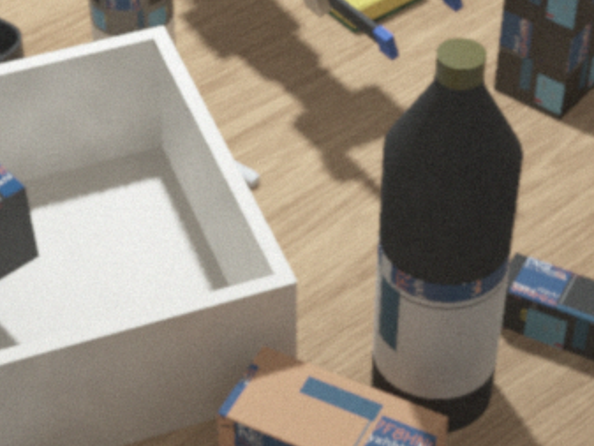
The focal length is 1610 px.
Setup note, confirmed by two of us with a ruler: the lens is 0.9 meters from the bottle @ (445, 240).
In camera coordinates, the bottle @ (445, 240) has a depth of 0.9 meters.
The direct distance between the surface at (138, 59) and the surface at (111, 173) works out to 0.095 meters.
